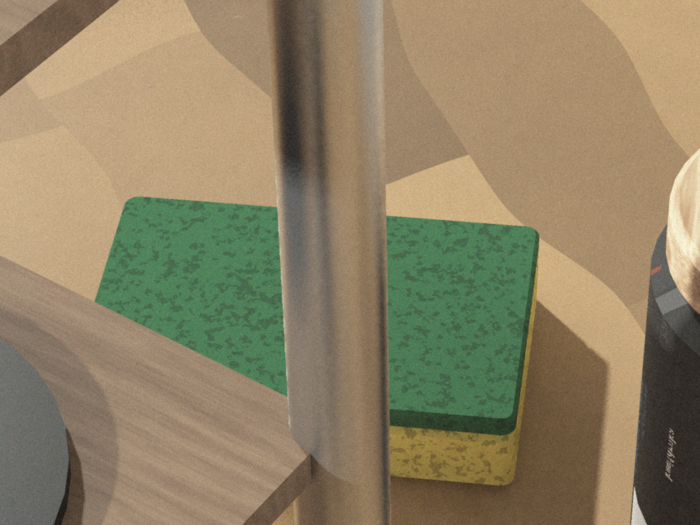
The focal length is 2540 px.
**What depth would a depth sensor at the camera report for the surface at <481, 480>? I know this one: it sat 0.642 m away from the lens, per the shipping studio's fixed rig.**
0.642 m

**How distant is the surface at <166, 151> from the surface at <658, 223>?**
~0.145 m

